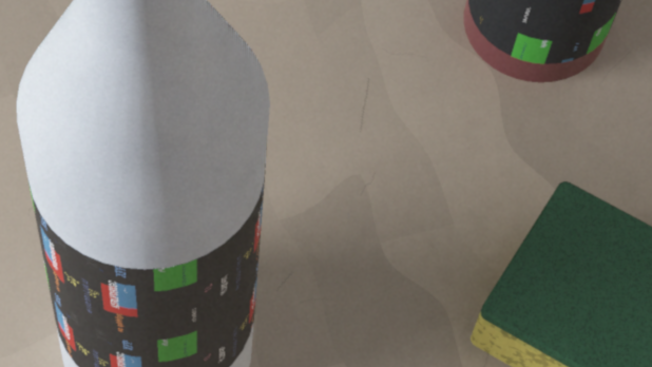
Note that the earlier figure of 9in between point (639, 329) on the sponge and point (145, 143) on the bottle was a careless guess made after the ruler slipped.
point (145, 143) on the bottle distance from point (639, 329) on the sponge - 10in
